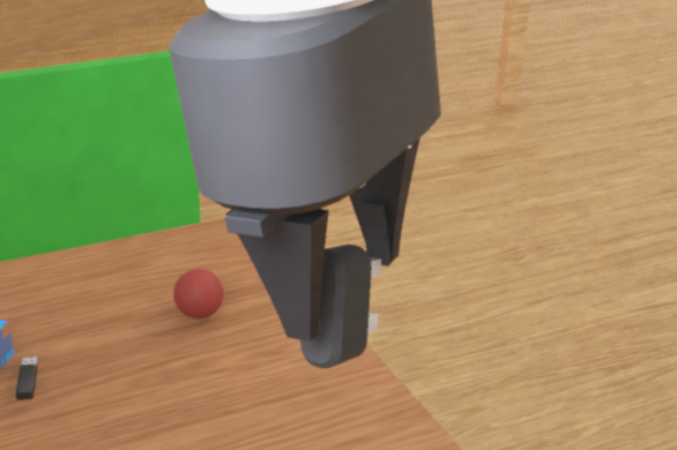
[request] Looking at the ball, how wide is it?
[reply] 45 mm
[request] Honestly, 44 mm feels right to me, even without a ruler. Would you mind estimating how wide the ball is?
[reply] 45 mm
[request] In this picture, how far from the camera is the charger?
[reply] 371 mm
